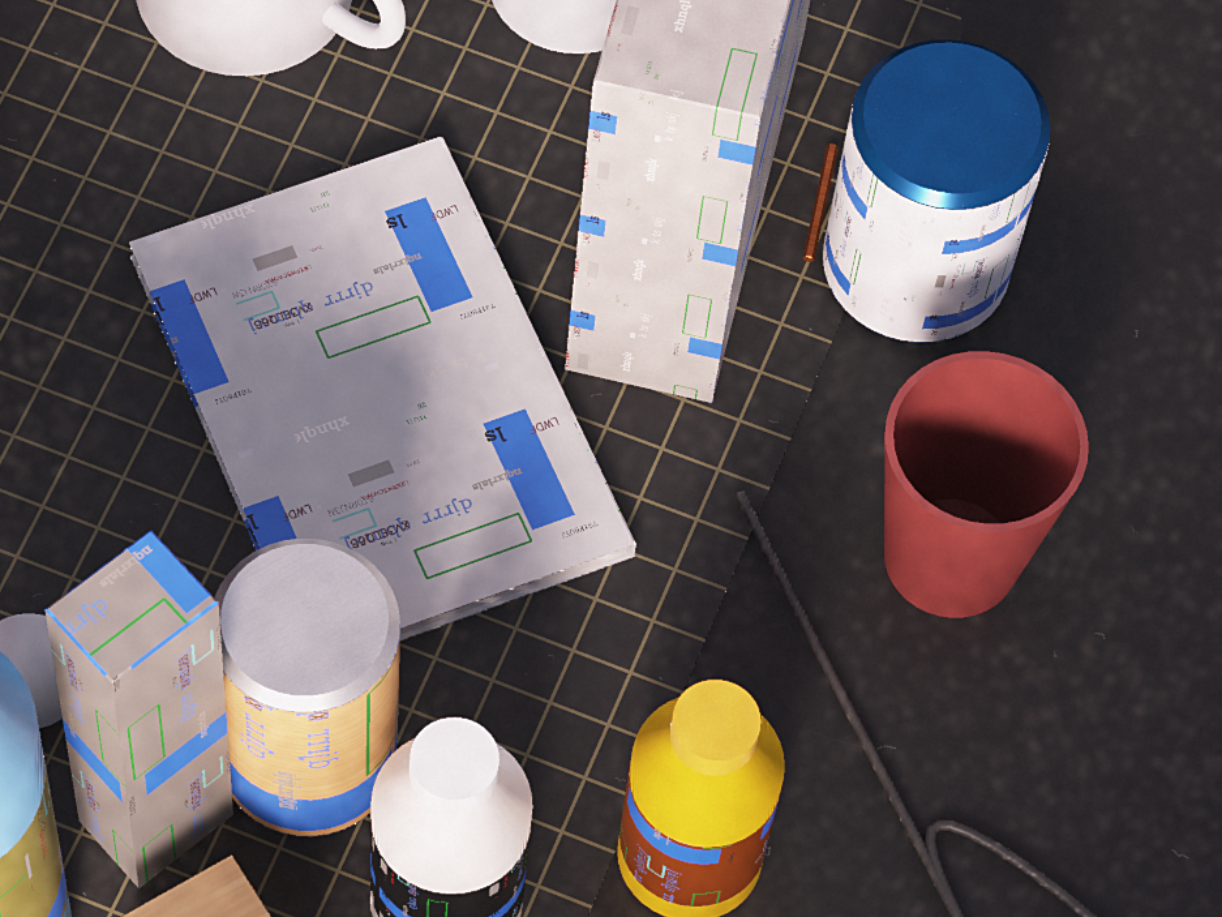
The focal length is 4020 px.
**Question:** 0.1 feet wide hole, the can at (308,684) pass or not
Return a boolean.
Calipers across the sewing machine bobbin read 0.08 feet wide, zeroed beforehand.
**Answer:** False

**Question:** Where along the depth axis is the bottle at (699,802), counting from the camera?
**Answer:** ~4.5 feet

